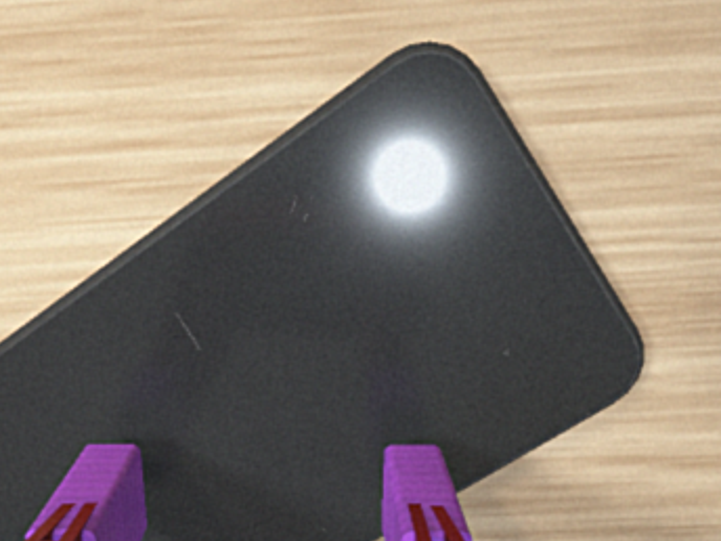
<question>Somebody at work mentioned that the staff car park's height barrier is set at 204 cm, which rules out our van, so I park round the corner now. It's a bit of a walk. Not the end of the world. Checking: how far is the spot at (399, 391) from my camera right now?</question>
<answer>12 cm</answer>
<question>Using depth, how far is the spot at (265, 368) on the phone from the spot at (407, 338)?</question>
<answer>3 cm</answer>
